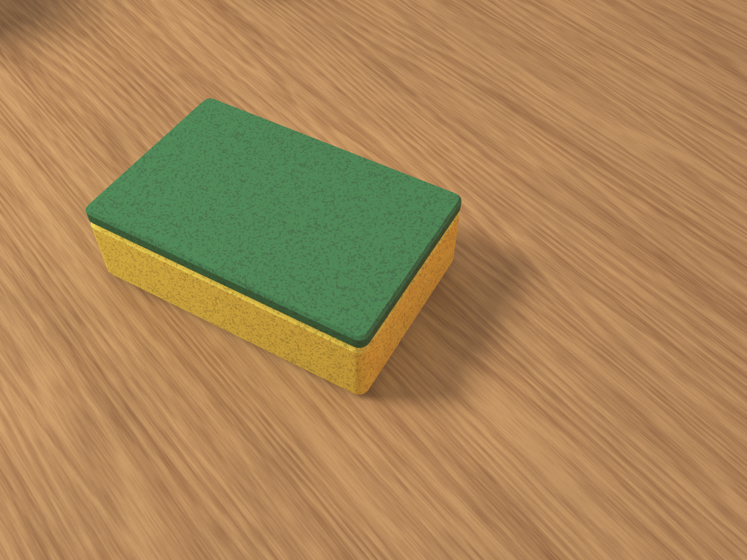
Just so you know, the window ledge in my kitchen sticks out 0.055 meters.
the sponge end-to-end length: 0.119 meters
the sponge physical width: 0.08 meters
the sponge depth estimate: 0.273 meters
